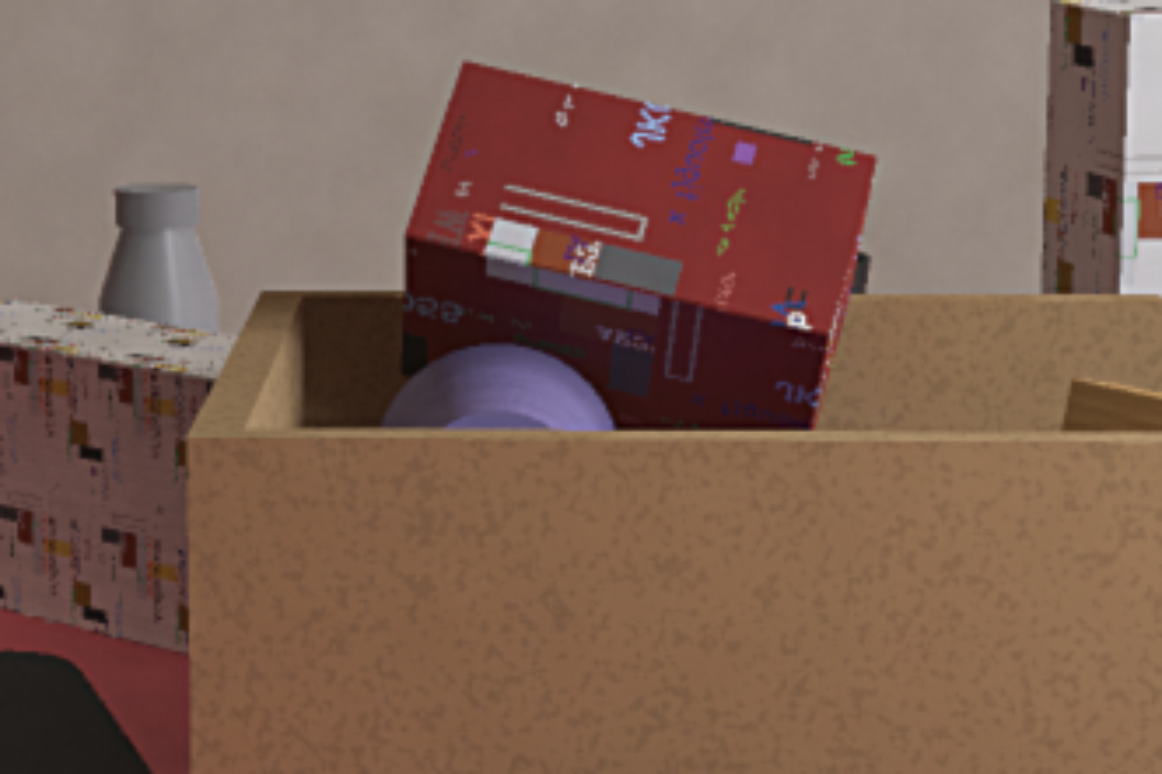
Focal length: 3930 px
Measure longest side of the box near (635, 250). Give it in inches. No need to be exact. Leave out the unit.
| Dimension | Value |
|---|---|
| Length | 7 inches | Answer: 7
